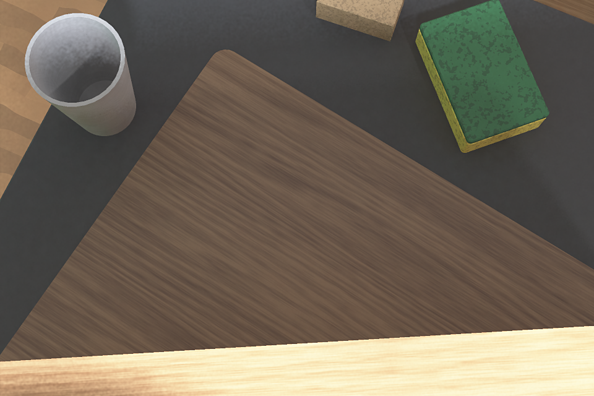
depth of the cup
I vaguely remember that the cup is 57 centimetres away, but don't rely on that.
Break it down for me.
Physical span ≈ 6.9 cm
Edge pixels: (59, 109), (116, 33)
Span in pixels = √((116 - 59)² + (109 - 33)²) = 95 px
Focal length ≈ 880 px
Depth = focal length · physical span / span in pixels = 880 · 6.9 / 95 = 63.9 cm
